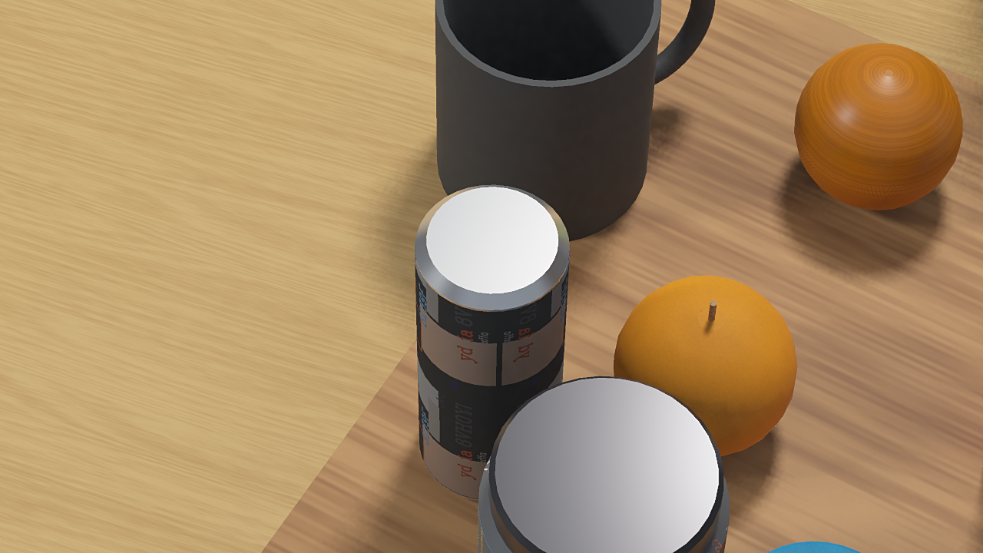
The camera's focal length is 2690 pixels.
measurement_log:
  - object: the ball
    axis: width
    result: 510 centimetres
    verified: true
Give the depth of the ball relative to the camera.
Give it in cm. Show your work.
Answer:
510 centimetres can't be right, so I'll go by the picture.
Physical size ≈ 6.6 cm
Edge pixels: (794, 126), (962, 126)
Size in pixels = 962 - 794 = 168 px
Distance = focal length · physical size / size in pixels = 2690 · 6.6 / 168 = 105.7 cm
